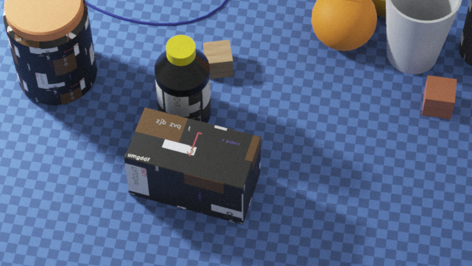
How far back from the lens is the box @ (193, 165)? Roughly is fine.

The depth is 1.2 m.

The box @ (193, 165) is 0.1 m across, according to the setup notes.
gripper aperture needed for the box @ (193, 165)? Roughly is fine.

It's 0.1 m.

